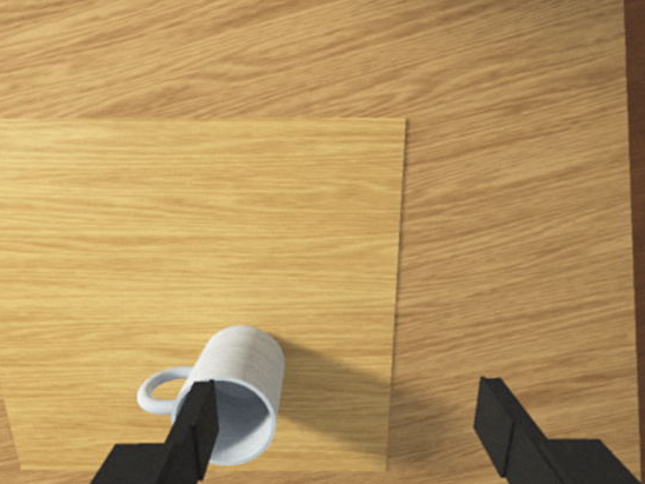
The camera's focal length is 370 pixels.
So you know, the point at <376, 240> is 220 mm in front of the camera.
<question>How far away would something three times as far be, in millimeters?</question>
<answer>It works out to 660 mm.</answer>
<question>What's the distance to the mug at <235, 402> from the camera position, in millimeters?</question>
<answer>237 mm from the camera.</answer>
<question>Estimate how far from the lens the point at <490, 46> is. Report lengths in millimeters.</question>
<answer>That's 197 mm.</answer>
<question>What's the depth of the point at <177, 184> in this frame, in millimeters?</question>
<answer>The depth is 210 mm.</answer>
